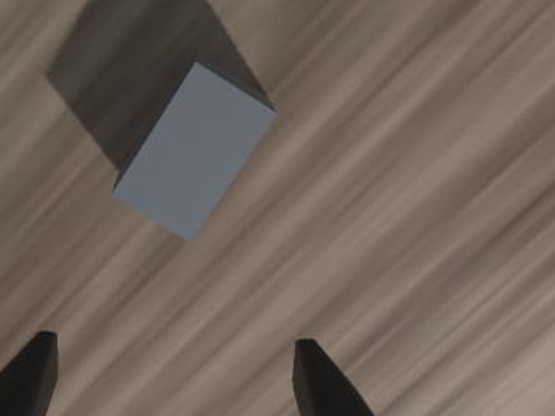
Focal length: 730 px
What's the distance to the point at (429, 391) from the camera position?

Its depth is about 23.2 centimetres.

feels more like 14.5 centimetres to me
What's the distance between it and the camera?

Approximately 23.2 centimetres.

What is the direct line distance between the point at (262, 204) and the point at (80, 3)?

Close to 7.4 centimetres.

